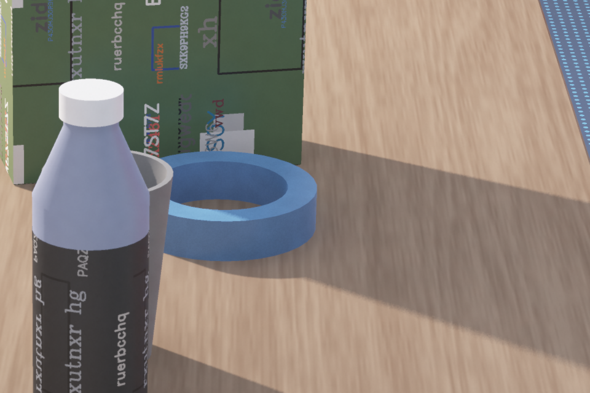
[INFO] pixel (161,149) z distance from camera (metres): 1.64
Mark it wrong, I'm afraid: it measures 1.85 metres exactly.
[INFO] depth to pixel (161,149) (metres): 1.85
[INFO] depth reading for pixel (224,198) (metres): 1.82
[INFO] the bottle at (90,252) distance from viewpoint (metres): 1.44
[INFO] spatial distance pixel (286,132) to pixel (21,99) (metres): 0.19
